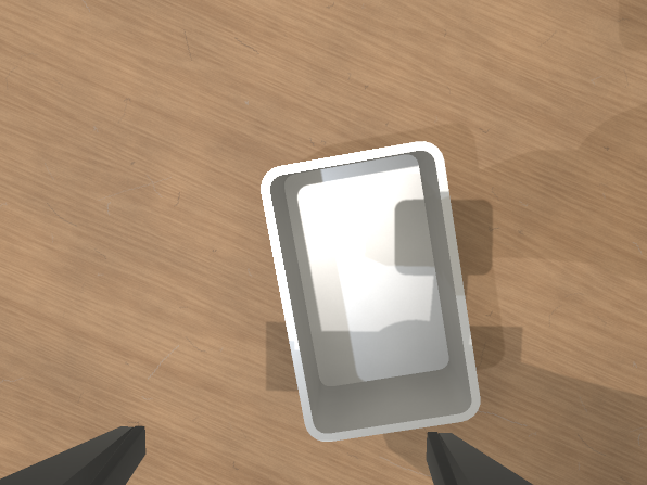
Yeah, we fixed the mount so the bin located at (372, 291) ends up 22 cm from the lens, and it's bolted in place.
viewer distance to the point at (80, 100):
21.8 cm
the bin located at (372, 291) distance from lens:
22 cm
